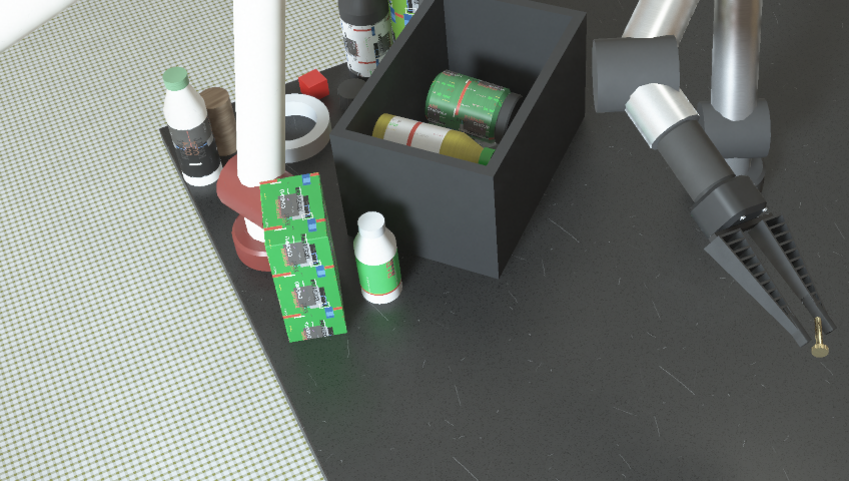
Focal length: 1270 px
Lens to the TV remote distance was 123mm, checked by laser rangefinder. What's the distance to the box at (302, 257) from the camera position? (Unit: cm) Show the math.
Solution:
Actual size ≈ 18.9 cm
Edge pixels: (286, 177), (317, 337)
Apparent size = √((317 − 286)² + (337 − 177)²) = 163 px
Depth = focal length × actual size / apparent size = 1270 × 18.9 / 163 = 147.3 cm
